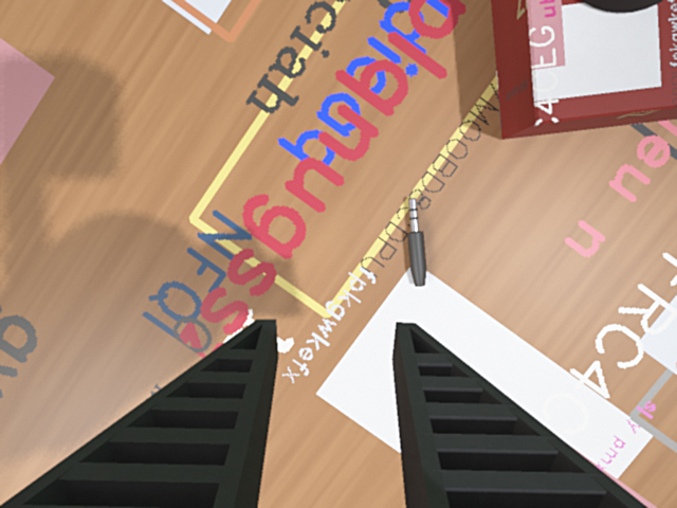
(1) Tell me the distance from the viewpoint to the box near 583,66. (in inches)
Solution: 6.1
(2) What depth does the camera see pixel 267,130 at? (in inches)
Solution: 7.8
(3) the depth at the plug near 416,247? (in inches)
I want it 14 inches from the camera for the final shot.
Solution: 7.6
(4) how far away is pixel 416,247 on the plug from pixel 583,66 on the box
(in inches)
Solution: 3.3
